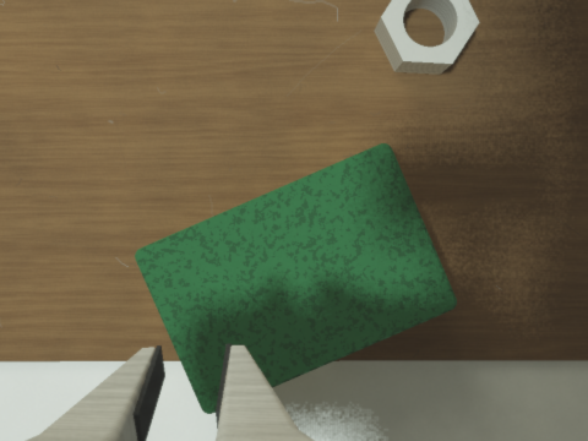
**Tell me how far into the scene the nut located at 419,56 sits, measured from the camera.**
212 mm

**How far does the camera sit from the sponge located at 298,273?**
196 mm

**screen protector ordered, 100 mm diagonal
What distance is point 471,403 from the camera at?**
235 mm

